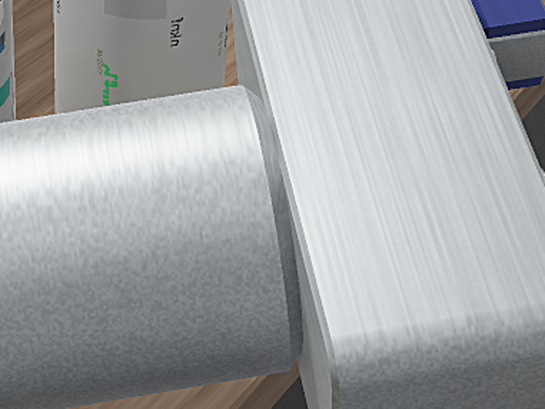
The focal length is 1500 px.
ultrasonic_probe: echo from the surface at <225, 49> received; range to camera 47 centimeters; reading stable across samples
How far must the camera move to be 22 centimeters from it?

25 centimeters

